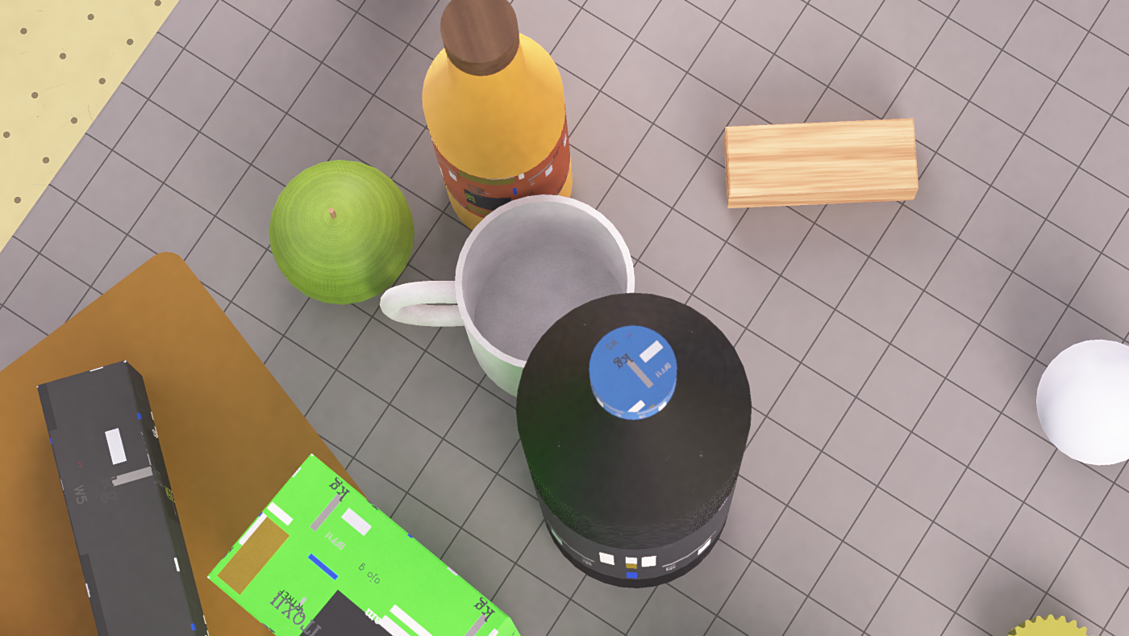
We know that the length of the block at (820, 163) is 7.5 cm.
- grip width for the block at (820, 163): 3.2 cm.
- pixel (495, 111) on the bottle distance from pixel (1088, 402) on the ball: 25.3 cm.
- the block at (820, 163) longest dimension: 7.5 cm.
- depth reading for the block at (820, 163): 98.3 cm.
